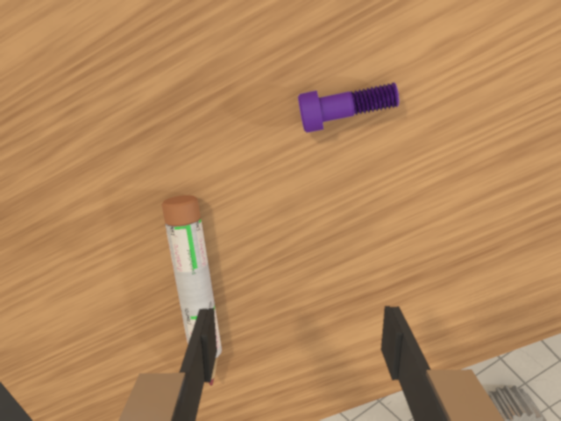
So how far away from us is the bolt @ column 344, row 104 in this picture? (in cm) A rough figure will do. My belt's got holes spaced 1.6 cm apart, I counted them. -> 19 cm
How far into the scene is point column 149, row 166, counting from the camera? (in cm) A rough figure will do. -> 22 cm
